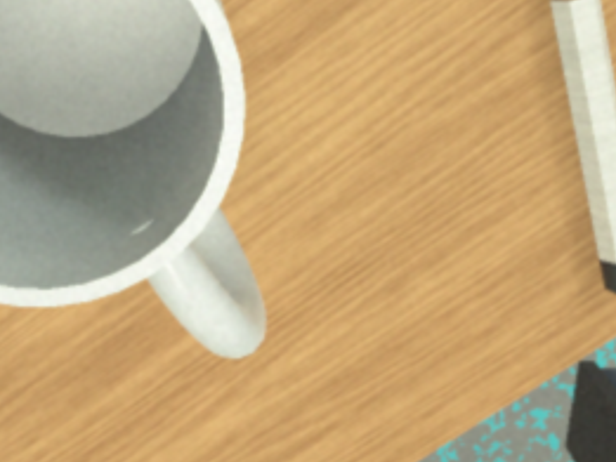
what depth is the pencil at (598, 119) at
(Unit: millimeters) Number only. 263
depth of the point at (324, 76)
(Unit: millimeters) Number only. 261
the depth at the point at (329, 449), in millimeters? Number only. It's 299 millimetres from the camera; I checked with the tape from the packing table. 299
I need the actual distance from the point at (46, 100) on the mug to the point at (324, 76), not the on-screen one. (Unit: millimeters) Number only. 65
